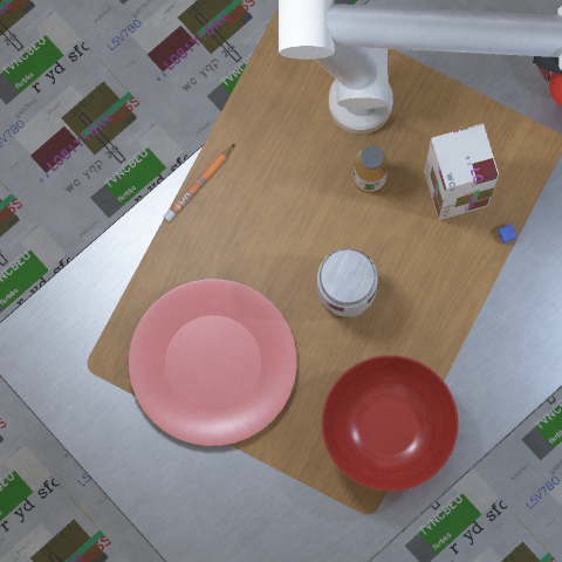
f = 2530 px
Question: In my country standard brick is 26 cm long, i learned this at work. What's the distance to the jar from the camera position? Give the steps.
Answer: True span ≈ 7.7 cm
Opposite edges: (317, 282), (376, 282)
Span in the image = 376 − 317 = 59 px
Depth = focal length × true span ÷ span in the image = 2530 × 7.7 ÷ 59 = 330.2 cm
